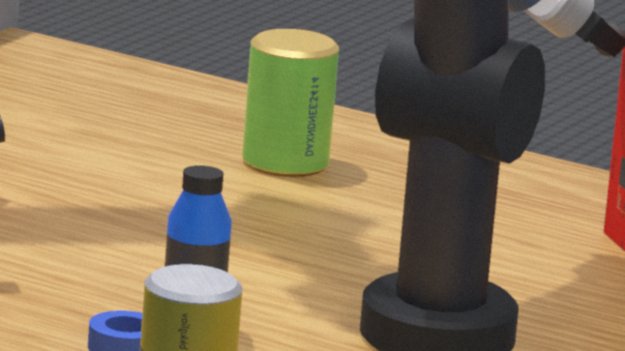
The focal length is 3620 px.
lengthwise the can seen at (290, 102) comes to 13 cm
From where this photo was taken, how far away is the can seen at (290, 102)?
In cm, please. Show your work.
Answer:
Real span ~ 13.0 cm (your figure)
Opposite edges: (284, 176), (296, 29)
Span in pixels = sqrt((296 - 284)**2 + (176 - 29)**2) = 147 px
Depth = focal length * real span / span in pixels = 3620 * 13.0 / 147 = 320.1 cm
